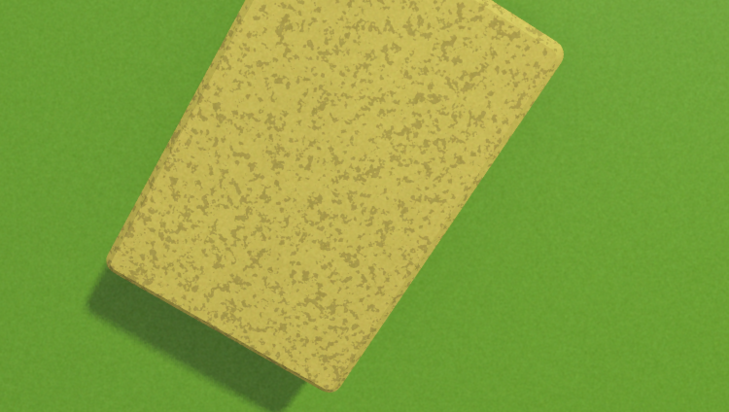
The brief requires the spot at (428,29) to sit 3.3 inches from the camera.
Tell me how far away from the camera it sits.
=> About 7.4 inches.
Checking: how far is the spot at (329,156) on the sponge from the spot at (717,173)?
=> It comes to 4.6 inches.
